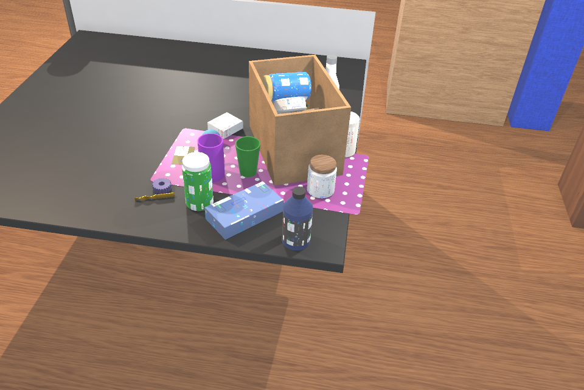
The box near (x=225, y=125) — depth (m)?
1.68
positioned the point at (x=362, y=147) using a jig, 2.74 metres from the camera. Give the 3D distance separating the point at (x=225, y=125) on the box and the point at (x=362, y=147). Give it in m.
1.19
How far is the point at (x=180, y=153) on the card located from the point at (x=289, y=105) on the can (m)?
0.37
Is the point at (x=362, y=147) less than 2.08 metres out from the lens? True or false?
false
